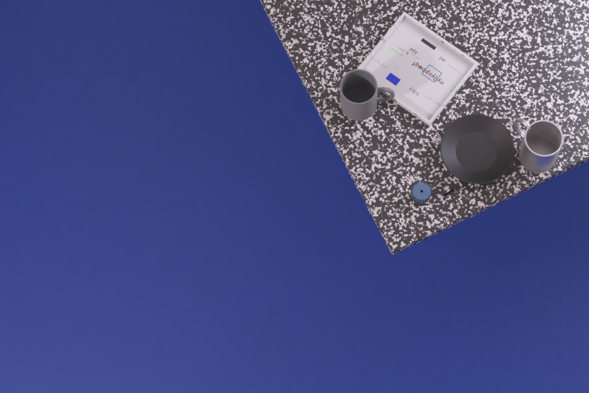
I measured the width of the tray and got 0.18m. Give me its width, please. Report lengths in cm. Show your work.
True size = 18.0 cm, as given
Answer: 18.0 cm
